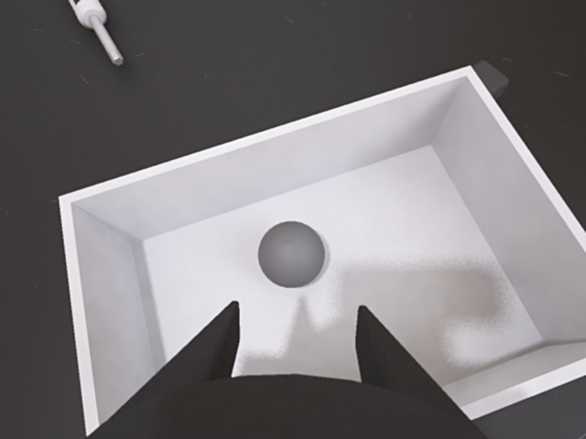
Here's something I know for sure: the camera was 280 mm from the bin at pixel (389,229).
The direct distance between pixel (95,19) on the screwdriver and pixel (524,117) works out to 393 mm.
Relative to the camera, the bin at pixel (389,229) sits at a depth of 280 mm.
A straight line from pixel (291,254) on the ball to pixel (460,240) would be 129 mm long.
